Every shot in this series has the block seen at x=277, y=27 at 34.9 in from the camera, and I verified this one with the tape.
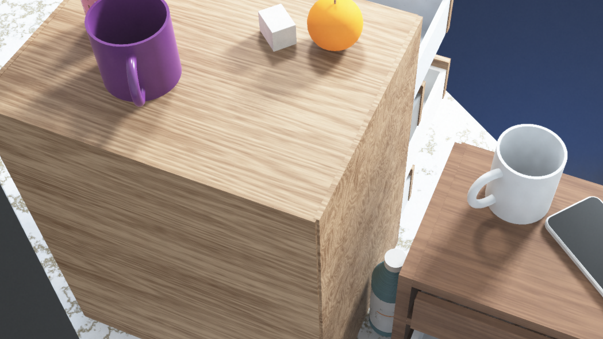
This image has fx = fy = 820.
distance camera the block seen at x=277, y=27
34.9 in
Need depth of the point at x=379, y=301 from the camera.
44.8 in
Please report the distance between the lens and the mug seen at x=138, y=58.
32.2 in
